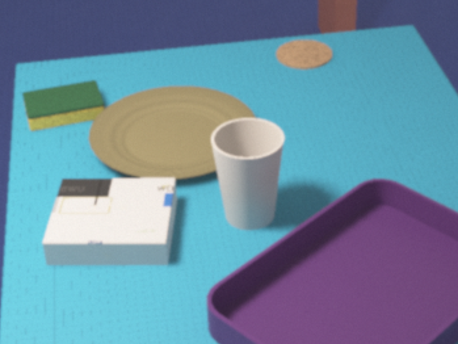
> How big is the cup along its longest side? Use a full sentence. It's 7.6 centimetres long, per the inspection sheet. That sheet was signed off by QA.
The longest visible dimension of the cup is 7.6 centimetres.
